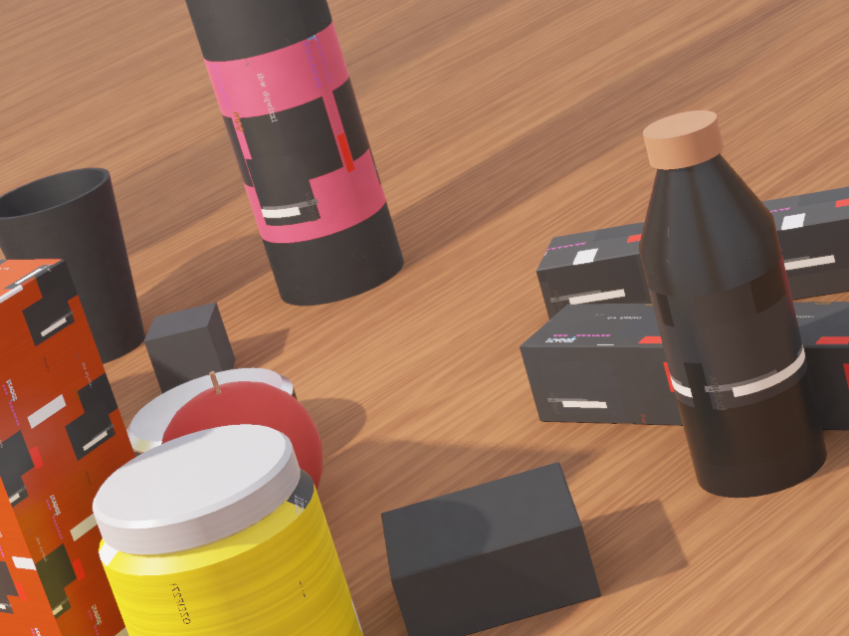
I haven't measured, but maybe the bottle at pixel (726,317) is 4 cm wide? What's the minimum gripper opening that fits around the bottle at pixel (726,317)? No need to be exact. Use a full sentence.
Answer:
For the bottle at pixel (726,317), the width is 5 cm.
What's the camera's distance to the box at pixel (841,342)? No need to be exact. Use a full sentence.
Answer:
The box at pixel (841,342) sits 90 cm from the camera.
